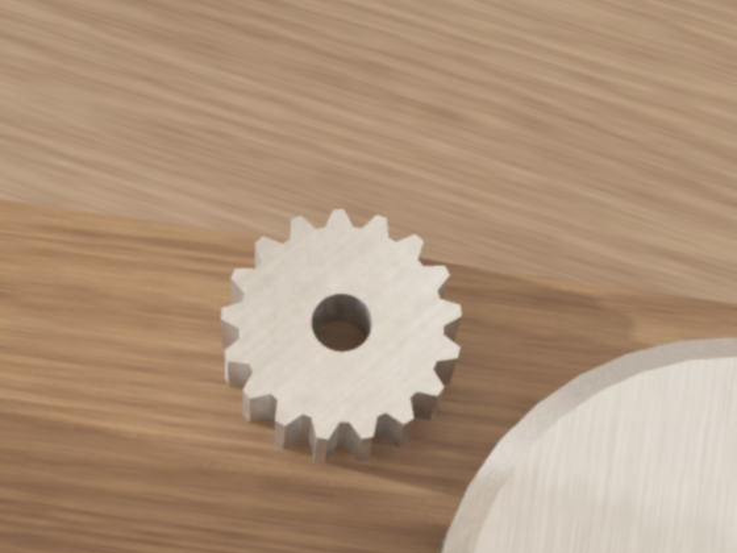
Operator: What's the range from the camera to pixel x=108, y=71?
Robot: About 37.5 centimeters.
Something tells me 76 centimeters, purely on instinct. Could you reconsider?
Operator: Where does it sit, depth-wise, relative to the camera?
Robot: About 37.5 centimeters.
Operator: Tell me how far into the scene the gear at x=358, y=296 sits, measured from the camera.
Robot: About 35 centimeters.
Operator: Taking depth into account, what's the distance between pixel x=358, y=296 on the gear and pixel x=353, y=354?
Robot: About 0.9 centimeters.
